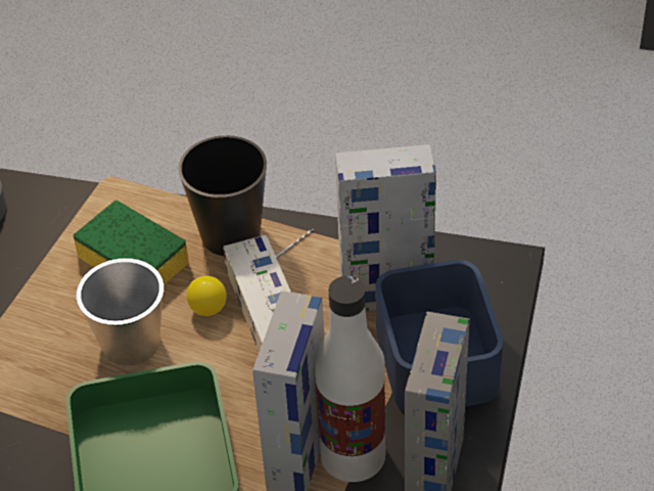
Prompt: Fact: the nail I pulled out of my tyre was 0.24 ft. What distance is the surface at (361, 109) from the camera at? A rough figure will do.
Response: 9 ft

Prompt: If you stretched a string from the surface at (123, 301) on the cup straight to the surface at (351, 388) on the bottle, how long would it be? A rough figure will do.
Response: 1 ft

